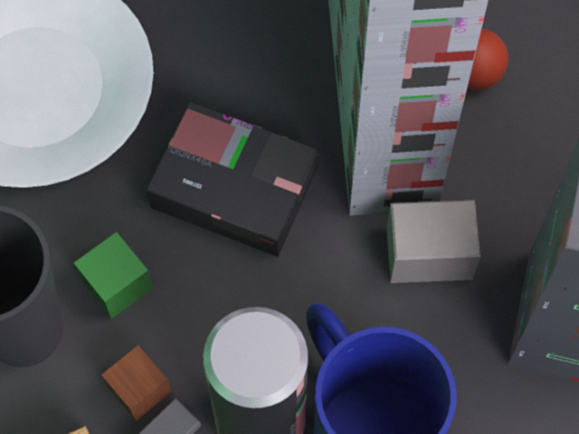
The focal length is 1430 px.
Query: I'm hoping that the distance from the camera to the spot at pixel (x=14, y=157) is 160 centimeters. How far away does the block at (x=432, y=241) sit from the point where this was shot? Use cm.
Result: 84 centimeters
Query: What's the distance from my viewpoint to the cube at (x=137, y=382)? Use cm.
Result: 82.3 centimeters
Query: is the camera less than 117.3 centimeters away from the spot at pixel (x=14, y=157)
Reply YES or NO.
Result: YES
